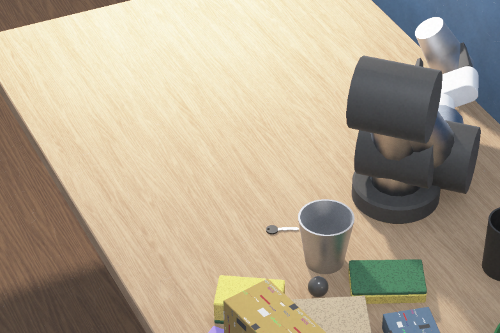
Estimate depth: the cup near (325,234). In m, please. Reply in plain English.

The distance from the camera to the cup near (325,234) is 2.03 m.

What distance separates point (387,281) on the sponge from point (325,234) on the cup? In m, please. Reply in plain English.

The distance from point (387,281) on the sponge to point (325,234) on the cup is 0.13 m.

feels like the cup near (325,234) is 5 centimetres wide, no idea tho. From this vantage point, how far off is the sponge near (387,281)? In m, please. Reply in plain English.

The z-distance from the camera to the sponge near (387,281) is 1.96 m.

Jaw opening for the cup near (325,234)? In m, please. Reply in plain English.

For the cup near (325,234), the width is 0.07 m.

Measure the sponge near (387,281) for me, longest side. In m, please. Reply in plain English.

The span of the sponge near (387,281) along its longest direction is 0.11 m.

